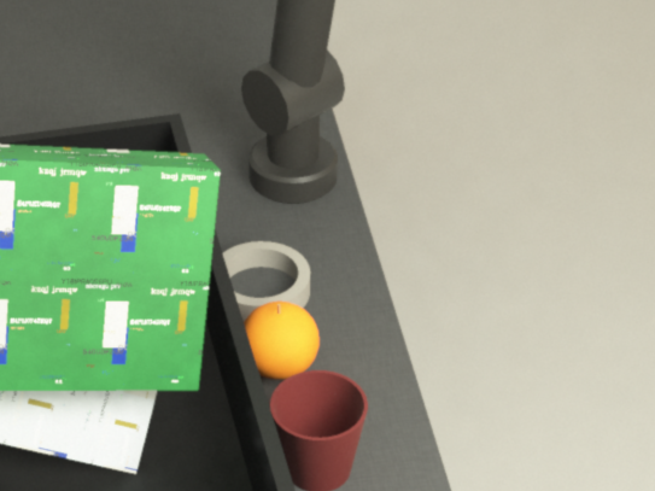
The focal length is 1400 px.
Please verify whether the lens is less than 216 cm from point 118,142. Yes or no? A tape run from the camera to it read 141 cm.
yes
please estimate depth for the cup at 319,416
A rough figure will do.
121 cm
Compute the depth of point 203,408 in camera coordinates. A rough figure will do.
126 cm
